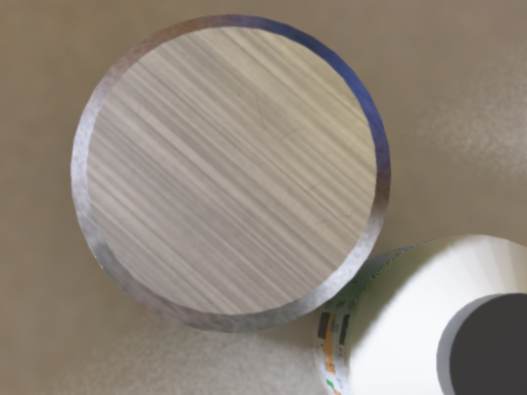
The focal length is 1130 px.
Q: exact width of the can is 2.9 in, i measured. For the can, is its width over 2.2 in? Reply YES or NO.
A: YES.
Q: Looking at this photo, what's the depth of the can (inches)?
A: 10.1
